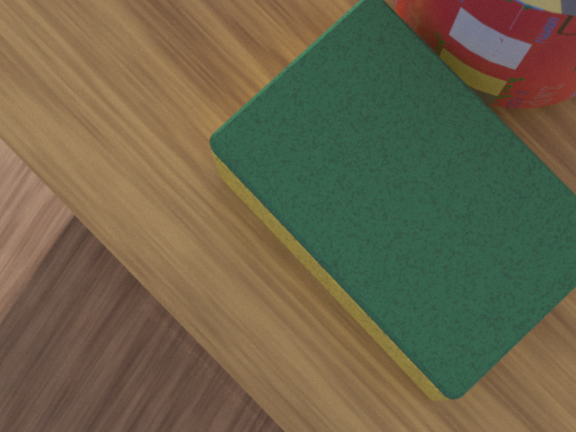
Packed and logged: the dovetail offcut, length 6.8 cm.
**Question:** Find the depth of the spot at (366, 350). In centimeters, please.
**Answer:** 33.5 cm.

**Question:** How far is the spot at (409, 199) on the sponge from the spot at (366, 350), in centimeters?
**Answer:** 5.3 cm.

